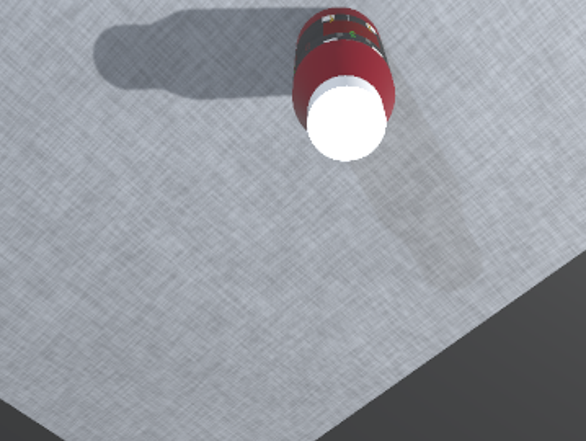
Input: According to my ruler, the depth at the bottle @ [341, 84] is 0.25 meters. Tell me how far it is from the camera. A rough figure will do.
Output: 0.25 meters
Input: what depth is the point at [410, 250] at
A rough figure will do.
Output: 0.38 meters
